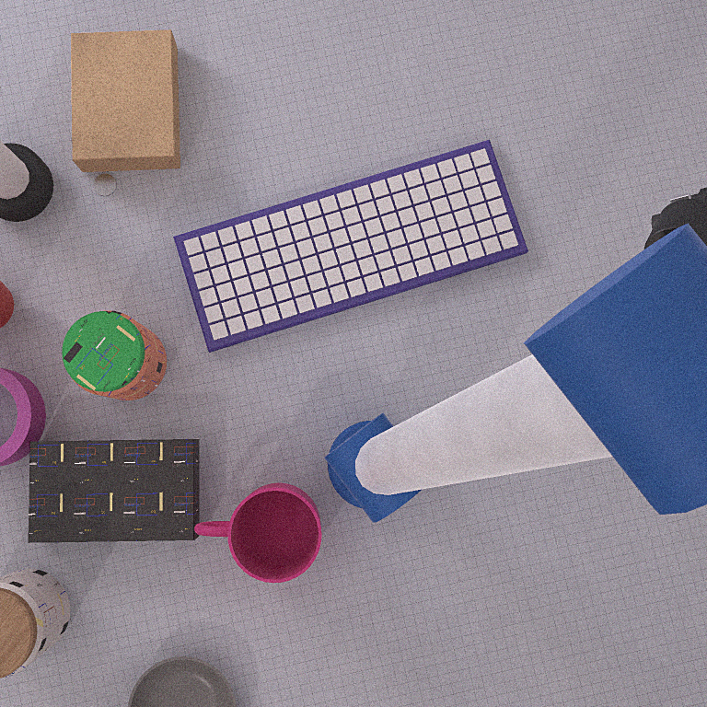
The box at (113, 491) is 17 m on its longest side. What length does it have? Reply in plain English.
About 16.9 cm, going by the photo. Is 17 m a typo?
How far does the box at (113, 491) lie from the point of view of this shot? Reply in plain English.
86.6 cm.
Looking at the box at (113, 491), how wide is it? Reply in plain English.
About 10 cm across.
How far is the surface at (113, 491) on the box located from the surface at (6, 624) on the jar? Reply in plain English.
Close to 15.8 cm.
